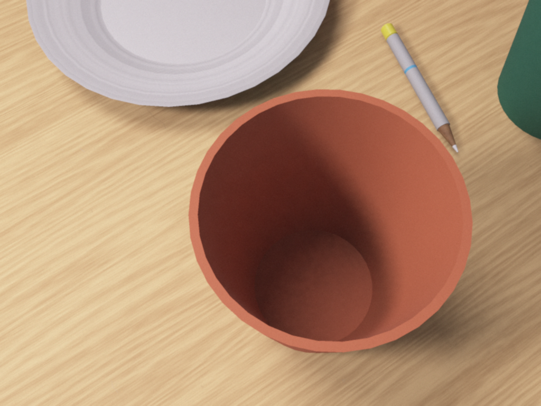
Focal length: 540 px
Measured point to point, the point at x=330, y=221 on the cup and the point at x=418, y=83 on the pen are 10.2 cm apart.
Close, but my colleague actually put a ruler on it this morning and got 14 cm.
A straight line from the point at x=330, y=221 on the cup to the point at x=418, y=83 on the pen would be 14 cm long.
